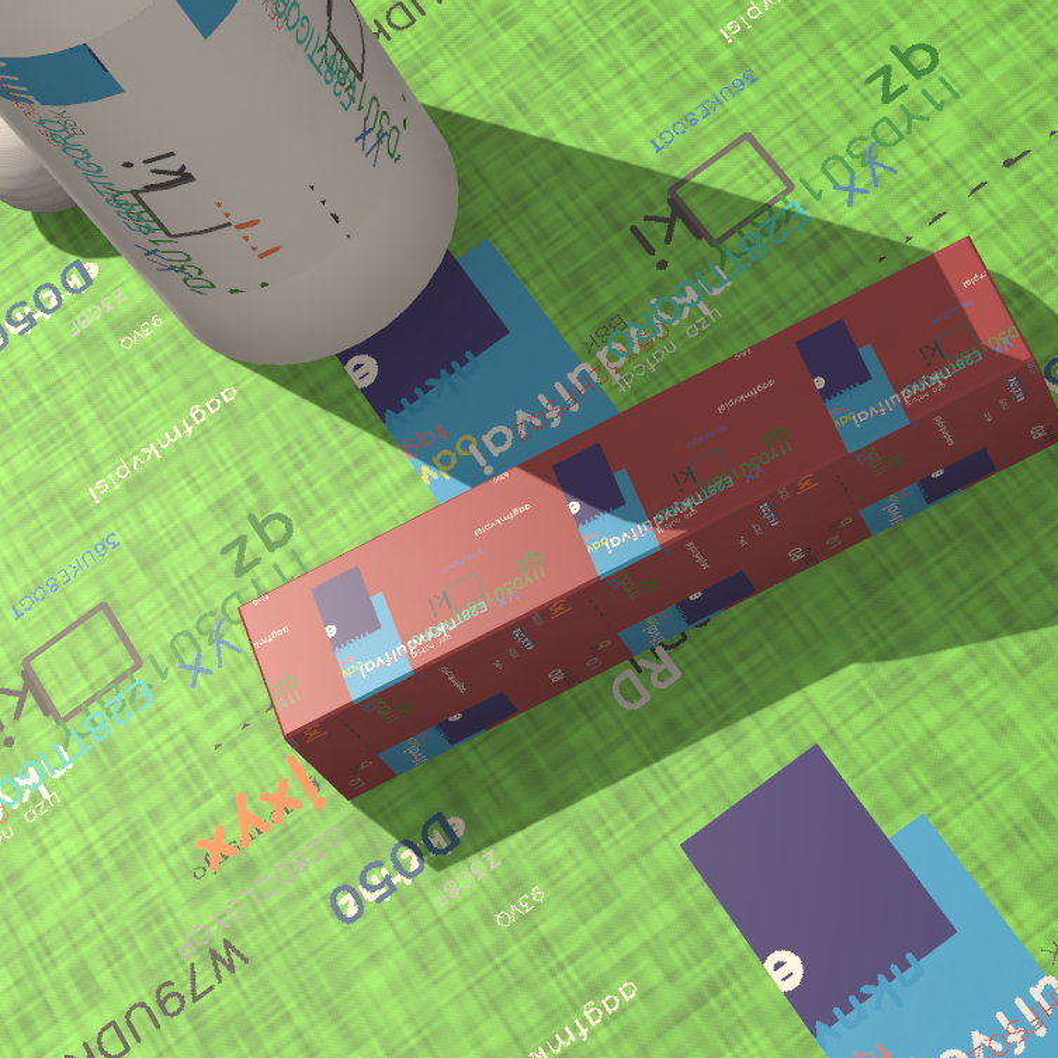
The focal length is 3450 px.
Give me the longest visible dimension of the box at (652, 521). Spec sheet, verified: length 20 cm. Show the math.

True span ≈ 20.0 cm (as stated)
Answer: 20.0 cm
